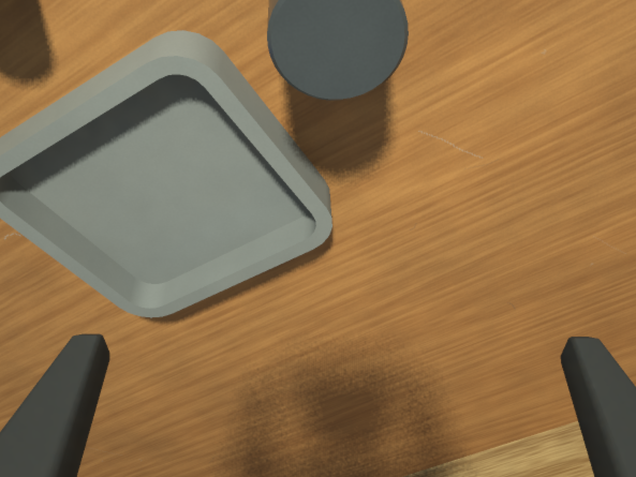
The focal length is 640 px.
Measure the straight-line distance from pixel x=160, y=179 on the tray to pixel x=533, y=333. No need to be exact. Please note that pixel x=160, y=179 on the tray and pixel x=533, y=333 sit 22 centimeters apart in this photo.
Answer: From pixel x=160, y=179 on the tray to pixel x=533, y=333 it is 22 centimeters.
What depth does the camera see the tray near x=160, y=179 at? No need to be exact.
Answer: The depth of the tray near x=160, y=179 is 27 centimeters.
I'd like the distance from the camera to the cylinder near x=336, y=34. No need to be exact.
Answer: The distance between the lens and the cylinder near x=336, y=34 is 17 centimeters.
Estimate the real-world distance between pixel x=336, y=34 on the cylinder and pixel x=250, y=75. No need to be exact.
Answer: The direct distance between pixel x=336, y=34 on the cylinder and pixel x=250, y=75 works out to 7 centimeters.
